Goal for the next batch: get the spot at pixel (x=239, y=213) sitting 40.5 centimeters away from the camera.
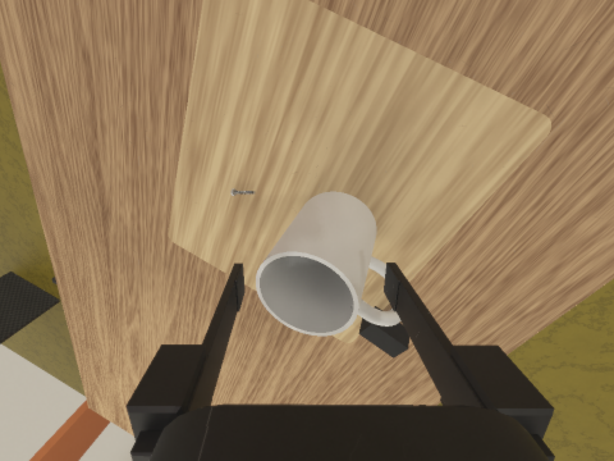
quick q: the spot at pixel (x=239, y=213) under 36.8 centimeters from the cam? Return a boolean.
true

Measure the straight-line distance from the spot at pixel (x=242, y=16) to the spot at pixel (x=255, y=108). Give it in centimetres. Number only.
6.1

